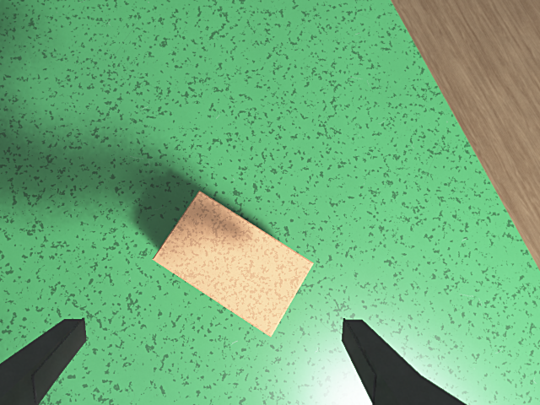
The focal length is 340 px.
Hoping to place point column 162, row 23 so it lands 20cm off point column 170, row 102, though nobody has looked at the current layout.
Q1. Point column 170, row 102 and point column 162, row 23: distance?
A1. About 7cm, straight-line.

